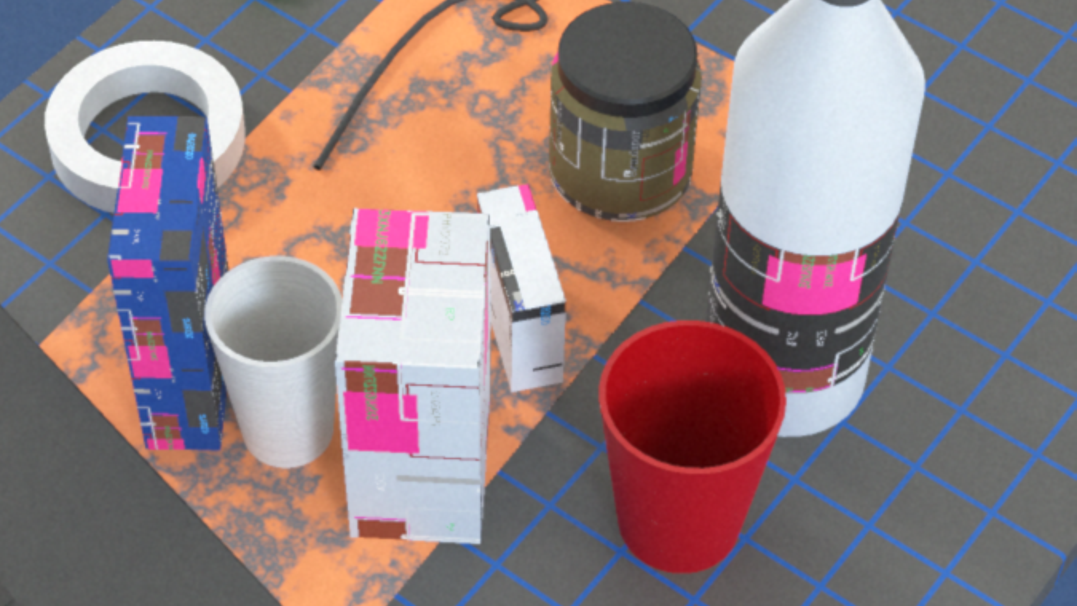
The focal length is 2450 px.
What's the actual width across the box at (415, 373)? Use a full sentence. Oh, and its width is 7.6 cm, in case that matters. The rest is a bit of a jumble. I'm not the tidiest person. Edge to edge, the box at (415, 373) spans 7.6 cm.
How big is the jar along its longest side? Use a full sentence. Along its longest axis, the jar measures 12.3 cm.
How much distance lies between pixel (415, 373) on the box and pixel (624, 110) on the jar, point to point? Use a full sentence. A straight line from pixel (415, 373) on the box to pixel (624, 110) on the jar would be 24.2 cm long.
